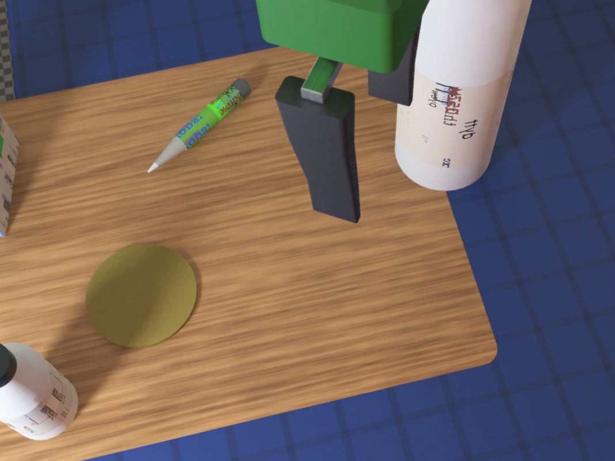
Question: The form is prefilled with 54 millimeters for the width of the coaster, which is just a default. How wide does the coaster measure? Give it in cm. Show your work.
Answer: Depth ≈ 71.2 cm
Opposite edges: (91, 321), (192, 270)
Size in pixels = √((192 - 91)² + (321 - 270)²) = 113 px
Focal length ≈ 840 px
Real size = depth · size in pixels / focal length = 71.2 · 113 / 840 = 9.6 cm
